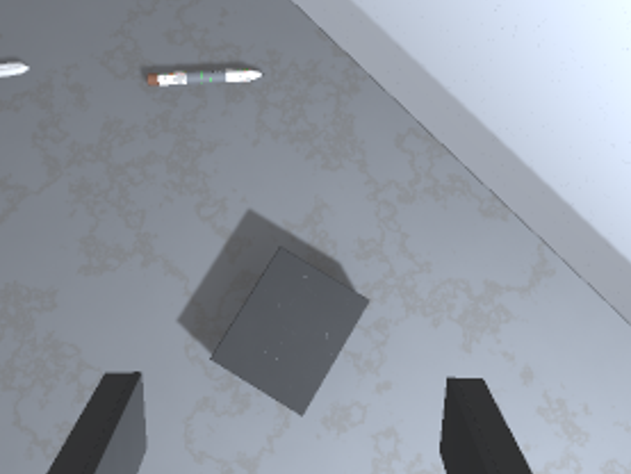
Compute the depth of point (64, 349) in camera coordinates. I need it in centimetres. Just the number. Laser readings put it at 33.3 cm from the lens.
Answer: 33.3
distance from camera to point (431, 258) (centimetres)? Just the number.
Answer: 35
